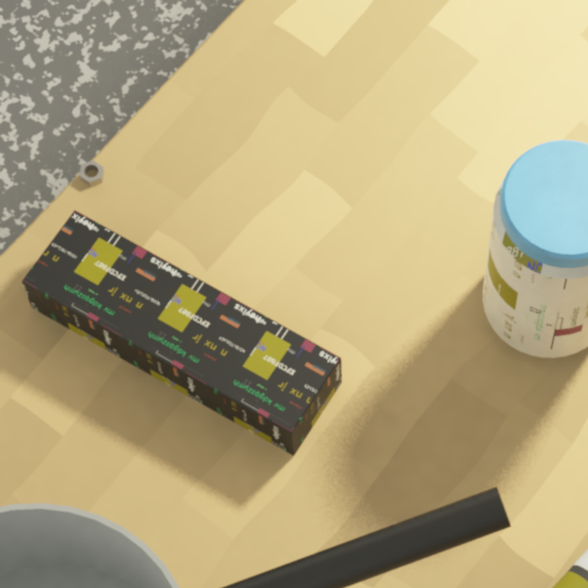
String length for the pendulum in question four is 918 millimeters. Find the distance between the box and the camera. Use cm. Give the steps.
Real size ≈ 6.2 cm
Endpoints: (155, 378), (208, 284)
Size in pixels = √((208 − 155)² + (378 − 284)²) = 108 px
Focal length ≈ 2070 px
Depth = focal length × real size ÷ size in pixels = 2070 × 6.2 ÷ 108 = 118.8 cm
